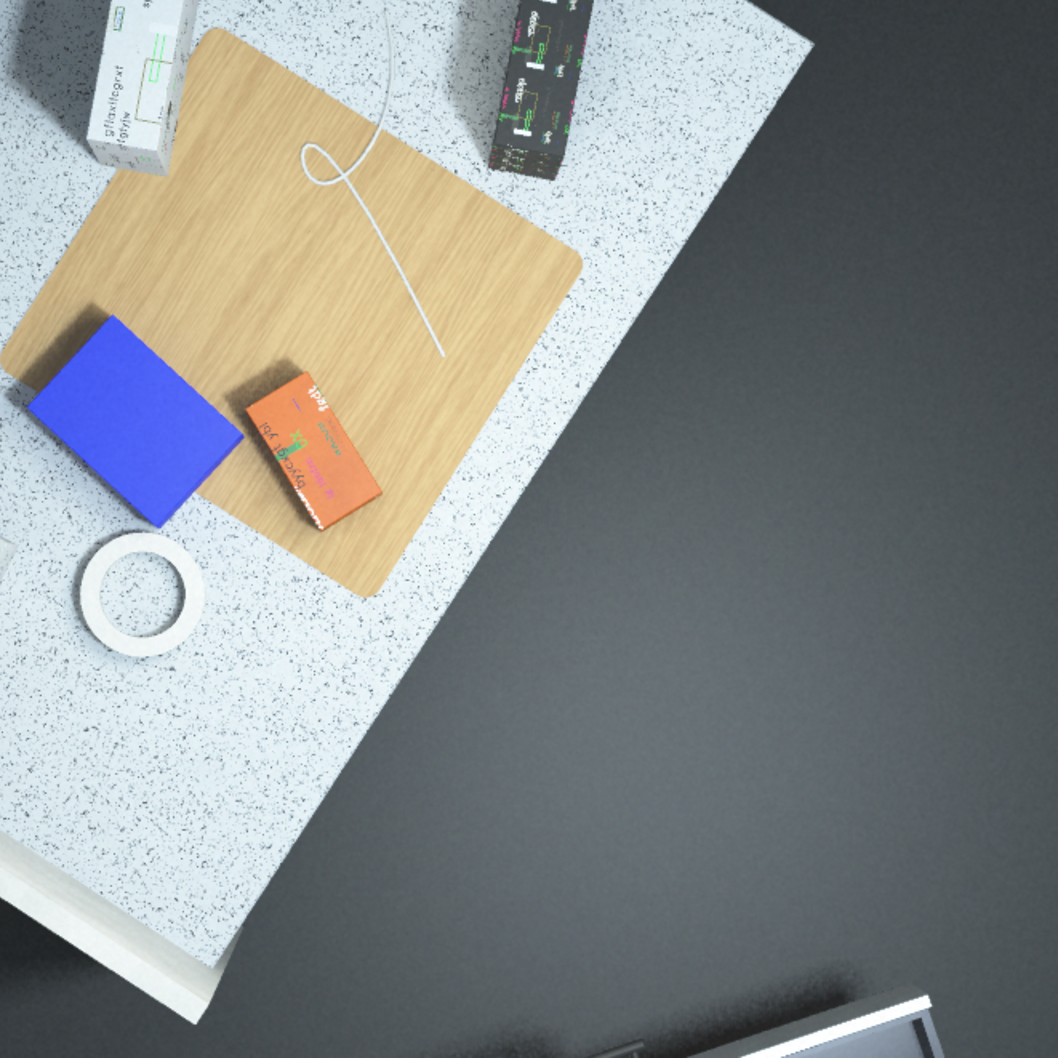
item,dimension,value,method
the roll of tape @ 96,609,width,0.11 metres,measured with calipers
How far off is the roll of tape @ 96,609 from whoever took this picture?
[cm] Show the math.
Real size = 11.0 cm, as given
Endpoints: (80, 594), (204, 594)
Apparent size = 204 - 80 = 124 px
Focal length ≈ 4360 px
Depth = focal length × real size / apparent size = 4360 × 11.0 / 124 = 386.8 cm
